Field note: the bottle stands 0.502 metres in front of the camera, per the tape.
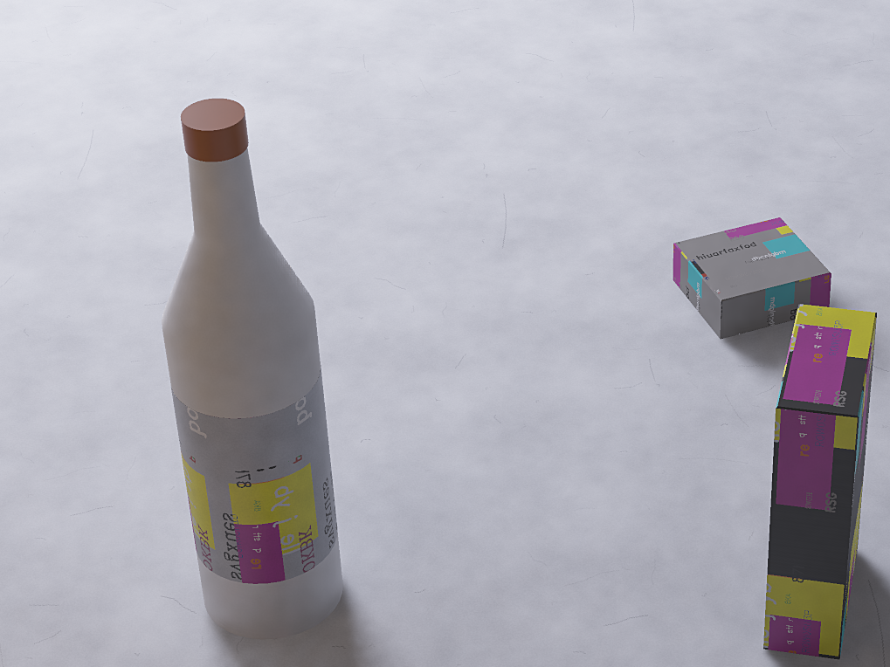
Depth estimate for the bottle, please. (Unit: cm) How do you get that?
Depth = 50.2 cm (your figure)
There's nothing to calculate: the depth is 50.2 cm.
